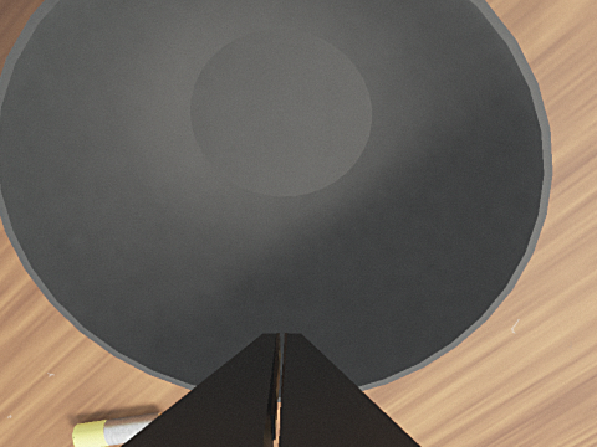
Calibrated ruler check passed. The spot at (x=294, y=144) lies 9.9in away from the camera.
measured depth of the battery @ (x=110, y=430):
12.5in.
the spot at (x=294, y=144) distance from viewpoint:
9.9in.
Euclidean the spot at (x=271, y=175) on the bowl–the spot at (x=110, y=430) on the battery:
5.5in.
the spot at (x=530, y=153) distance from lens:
7.8in.
